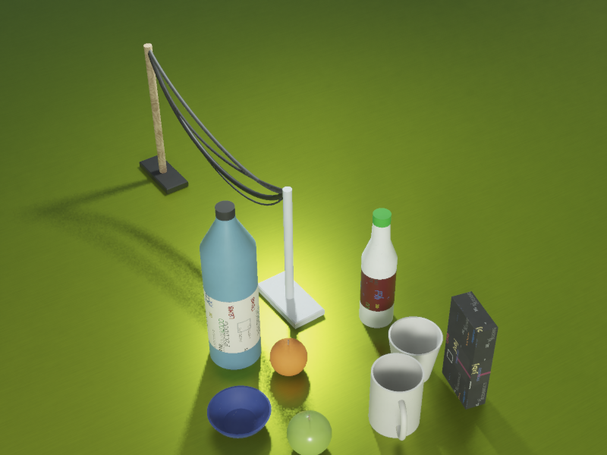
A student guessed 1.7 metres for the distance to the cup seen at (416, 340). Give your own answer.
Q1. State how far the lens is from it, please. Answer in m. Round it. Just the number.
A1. 1.6

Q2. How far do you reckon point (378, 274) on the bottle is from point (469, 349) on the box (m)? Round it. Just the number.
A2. 0.2

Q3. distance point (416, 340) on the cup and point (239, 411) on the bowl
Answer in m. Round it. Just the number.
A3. 0.3

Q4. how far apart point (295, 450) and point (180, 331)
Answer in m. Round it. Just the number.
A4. 0.3

